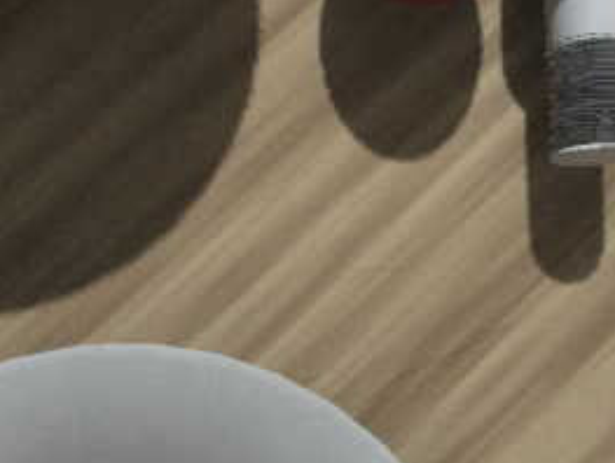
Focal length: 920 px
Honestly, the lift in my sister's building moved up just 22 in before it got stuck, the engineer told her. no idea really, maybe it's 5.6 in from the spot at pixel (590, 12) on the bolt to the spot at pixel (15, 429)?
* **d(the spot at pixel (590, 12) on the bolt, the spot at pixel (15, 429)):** 6.2 in
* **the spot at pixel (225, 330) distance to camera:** 8.6 in
